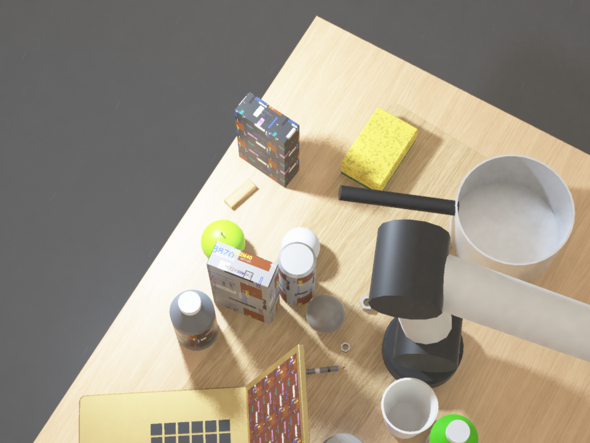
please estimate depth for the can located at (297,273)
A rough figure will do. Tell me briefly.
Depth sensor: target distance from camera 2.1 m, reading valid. 2.1 m.
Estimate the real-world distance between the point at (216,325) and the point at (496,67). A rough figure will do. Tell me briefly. Straight line: 1.5 m.
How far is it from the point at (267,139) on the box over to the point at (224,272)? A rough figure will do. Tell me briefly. It comes to 0.3 m.
